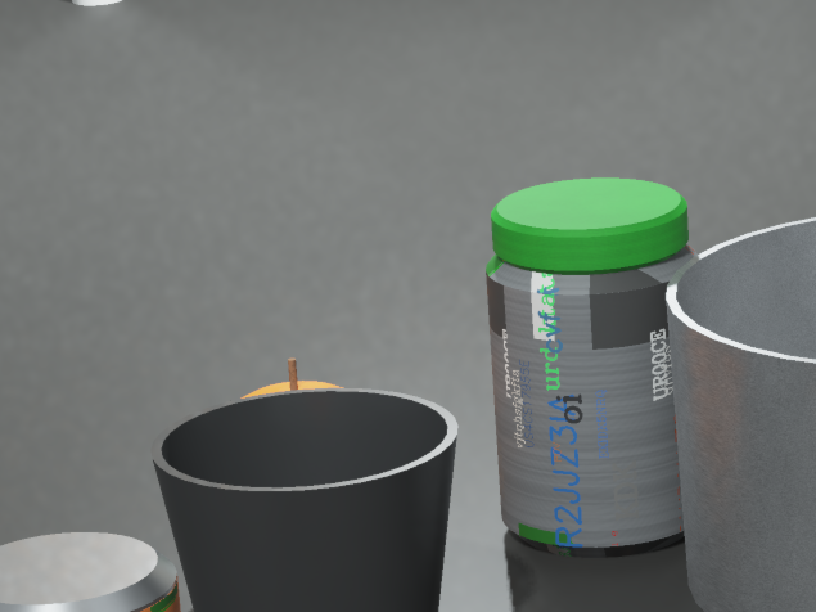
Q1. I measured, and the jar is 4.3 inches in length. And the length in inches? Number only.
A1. 4.3

